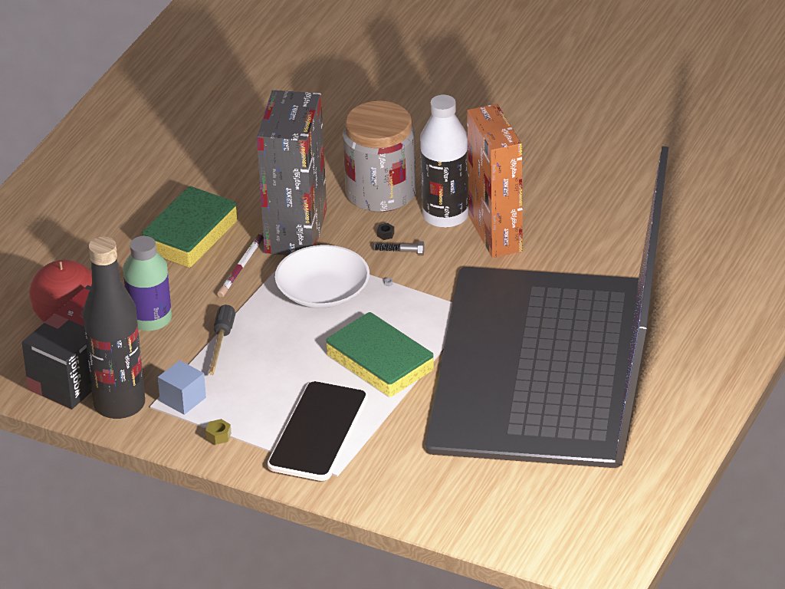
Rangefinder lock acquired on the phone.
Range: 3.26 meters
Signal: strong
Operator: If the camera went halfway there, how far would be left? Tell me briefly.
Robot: It works out to 1.63 meters.
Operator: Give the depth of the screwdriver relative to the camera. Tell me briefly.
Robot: The depth is 3.38 meters.
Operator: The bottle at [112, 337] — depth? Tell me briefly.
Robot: It's 3.23 meters away.
